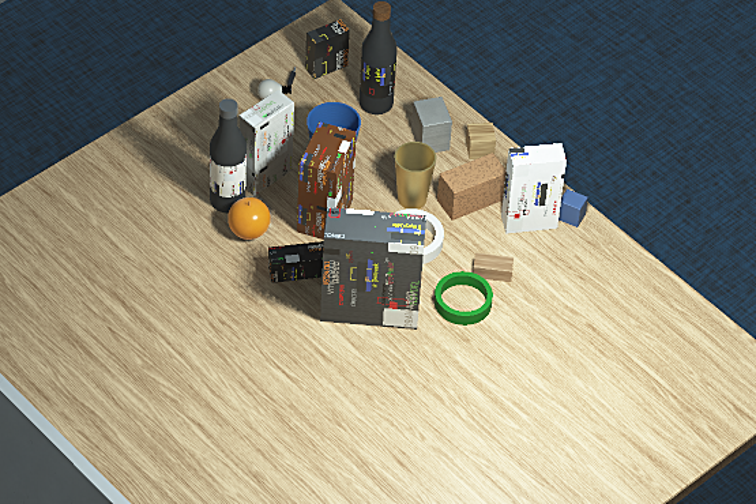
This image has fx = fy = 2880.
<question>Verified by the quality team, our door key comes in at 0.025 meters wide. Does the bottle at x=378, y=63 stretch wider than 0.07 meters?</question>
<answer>no</answer>
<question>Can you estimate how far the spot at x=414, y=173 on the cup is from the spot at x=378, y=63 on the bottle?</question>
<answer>Straight line: 0.24 meters.</answer>
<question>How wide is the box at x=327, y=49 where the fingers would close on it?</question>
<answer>Close to 0.08 meters.</answer>
